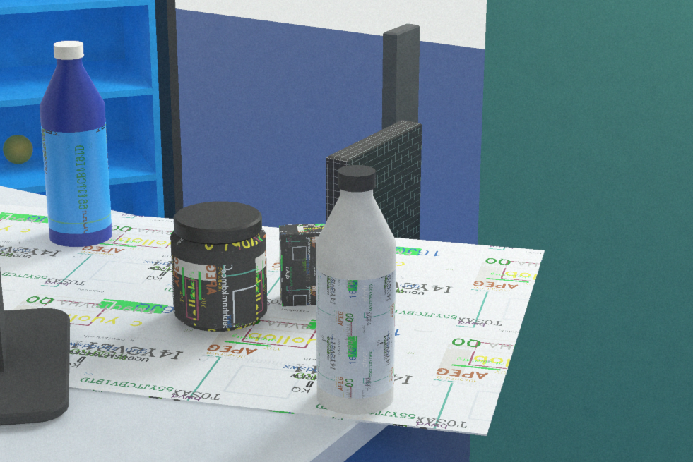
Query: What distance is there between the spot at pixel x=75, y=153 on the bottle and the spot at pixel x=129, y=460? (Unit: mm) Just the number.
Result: 488
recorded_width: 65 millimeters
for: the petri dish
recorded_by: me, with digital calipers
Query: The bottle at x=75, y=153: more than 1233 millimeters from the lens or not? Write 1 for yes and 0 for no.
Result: 1
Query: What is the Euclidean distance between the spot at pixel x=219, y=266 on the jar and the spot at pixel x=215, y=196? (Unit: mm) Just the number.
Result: 3081
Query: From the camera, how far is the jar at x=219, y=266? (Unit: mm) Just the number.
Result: 1329
